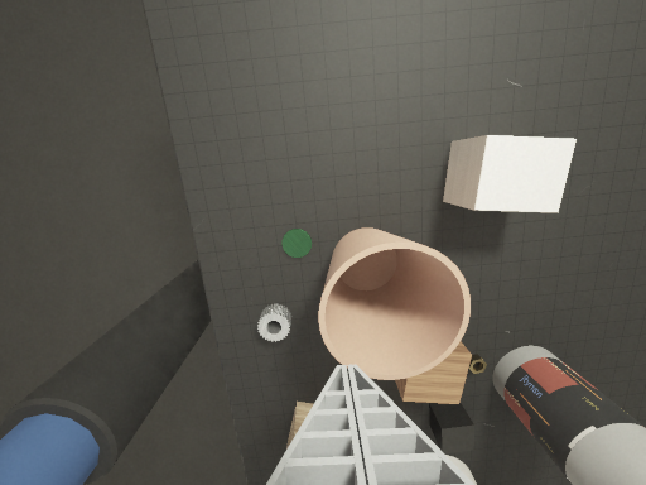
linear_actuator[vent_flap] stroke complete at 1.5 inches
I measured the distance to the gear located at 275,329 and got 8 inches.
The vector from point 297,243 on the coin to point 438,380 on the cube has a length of 5 inches.
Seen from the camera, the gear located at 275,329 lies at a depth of 8 inches.
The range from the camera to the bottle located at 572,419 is 6 inches.
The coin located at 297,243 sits 8 inches from the camera.
